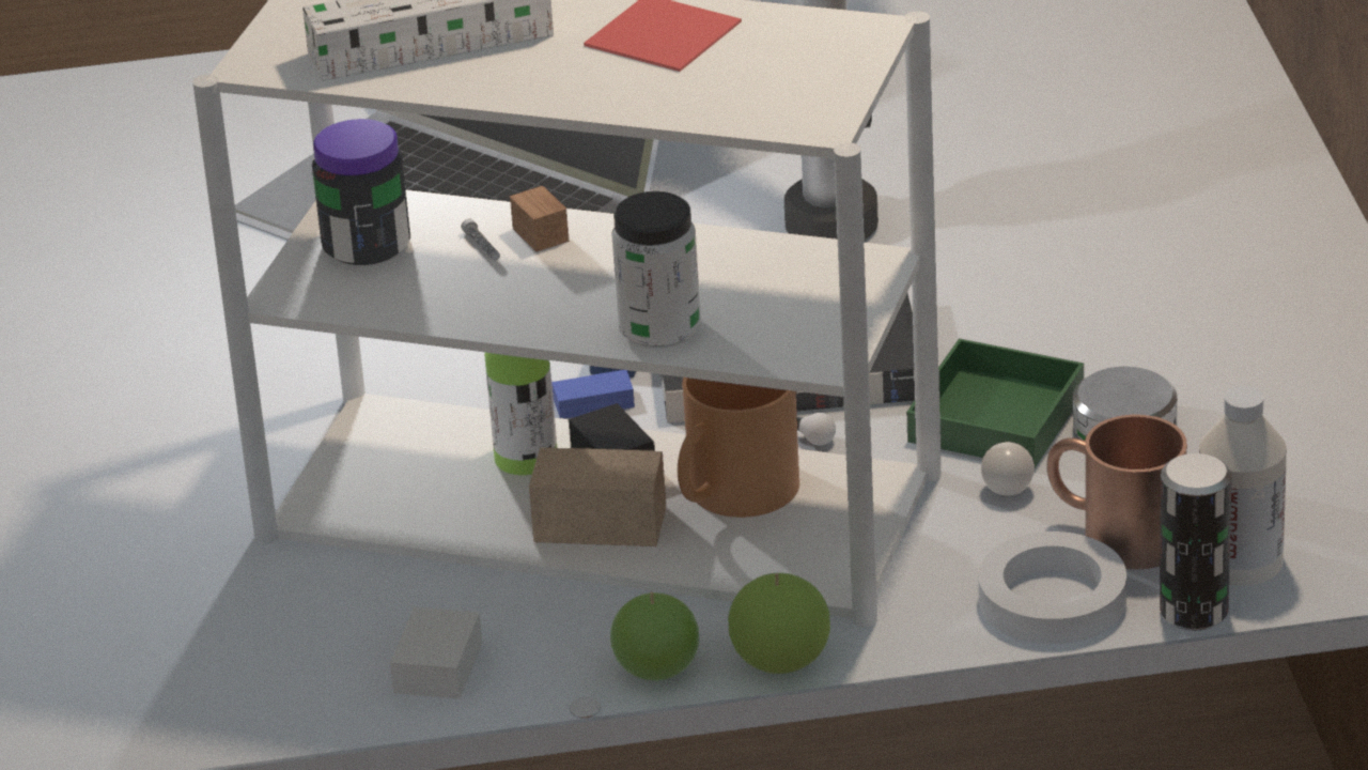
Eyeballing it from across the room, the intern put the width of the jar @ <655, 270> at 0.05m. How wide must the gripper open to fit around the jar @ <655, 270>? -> 0.06m
